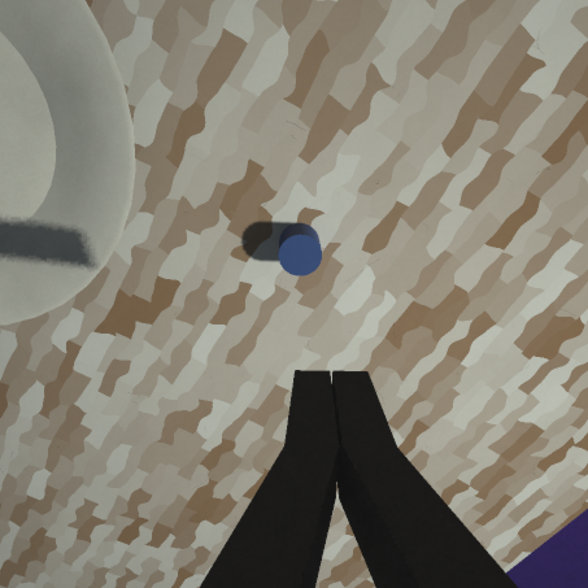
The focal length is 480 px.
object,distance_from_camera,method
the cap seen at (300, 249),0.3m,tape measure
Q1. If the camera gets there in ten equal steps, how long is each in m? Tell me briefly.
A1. Going by the figure you gave, it's 0.03m.

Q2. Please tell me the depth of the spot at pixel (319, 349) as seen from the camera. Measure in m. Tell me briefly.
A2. The depth is 0.361m.

